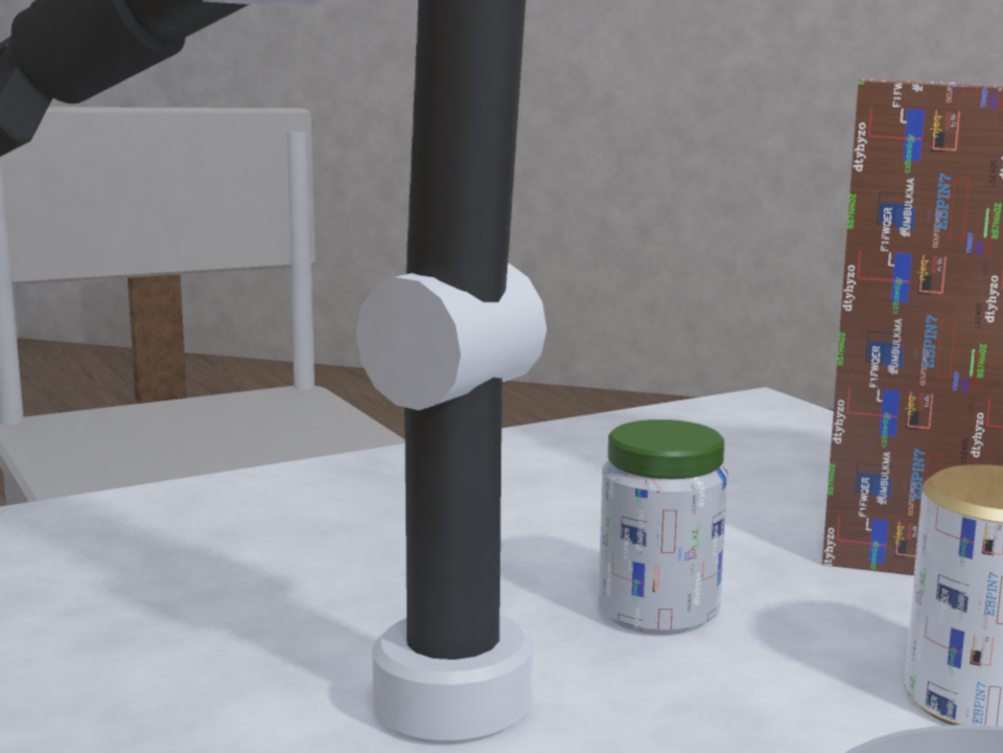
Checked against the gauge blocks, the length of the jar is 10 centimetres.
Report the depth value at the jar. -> 58.9 centimetres
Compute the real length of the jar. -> 10 centimetres
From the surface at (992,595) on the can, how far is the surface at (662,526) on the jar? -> 15.1 centimetres
